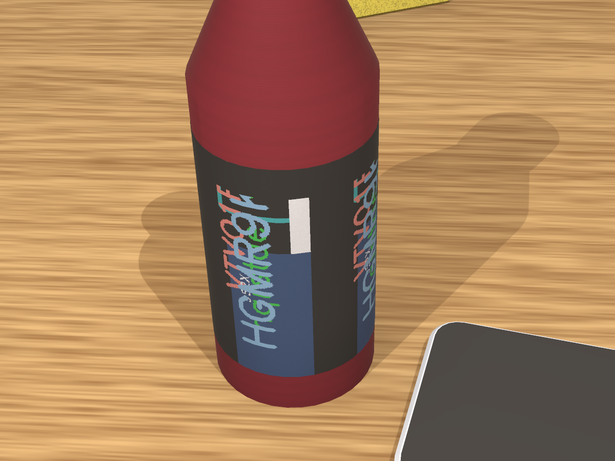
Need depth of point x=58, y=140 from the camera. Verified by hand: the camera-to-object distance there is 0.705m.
The range from the camera to point x=58, y=140 is 0.705m.

